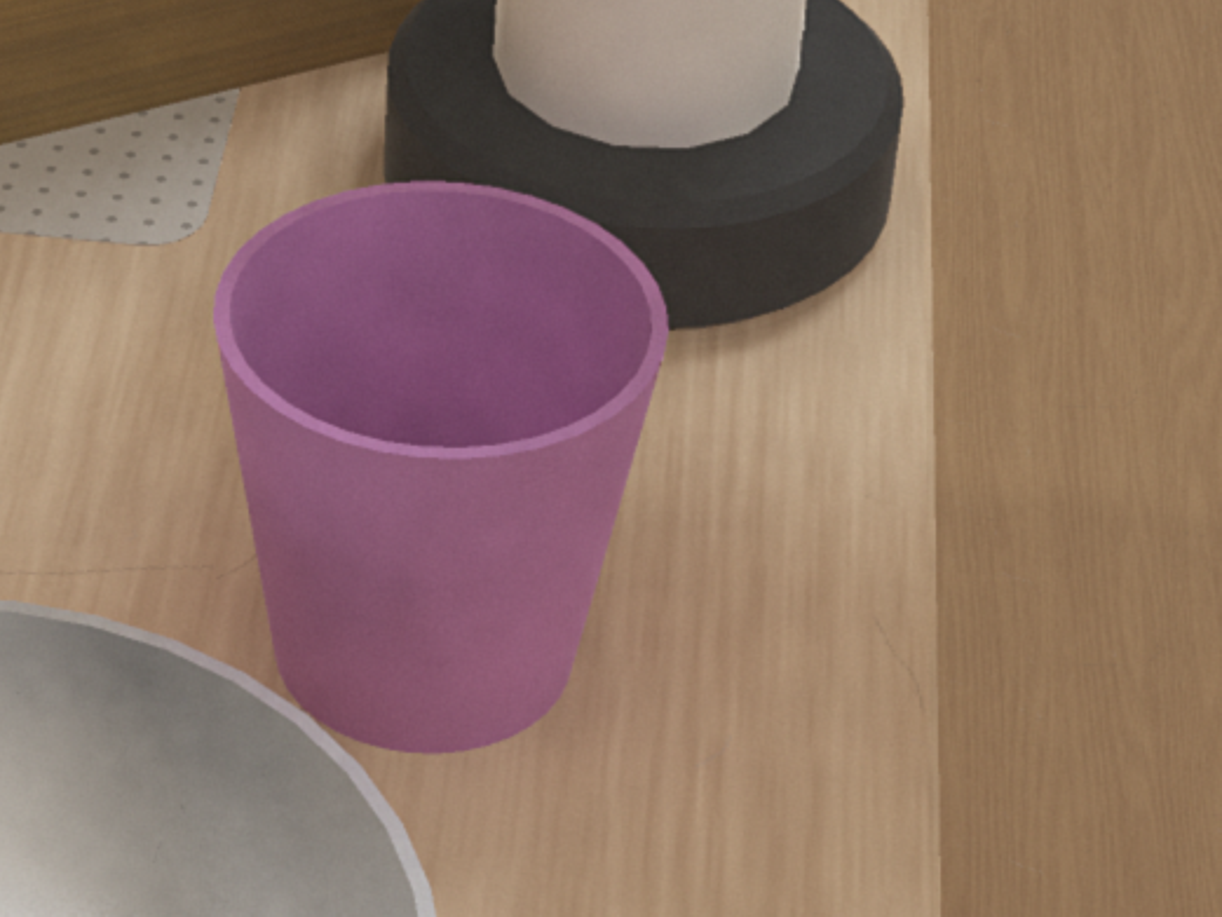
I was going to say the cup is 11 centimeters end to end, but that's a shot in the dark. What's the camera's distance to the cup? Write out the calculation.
Physical size: about 10.8 cm
Endpoints: (415, 183), (516, 732)
Apparent size = sqrt((516 - 415)^2 + (732 - 183)^2) = 558 px
Focal length: about 3830 px
Distance from the camera = focal length * physical size / apparent size = 3830 * 10.8 / 558 = 74.1 cm
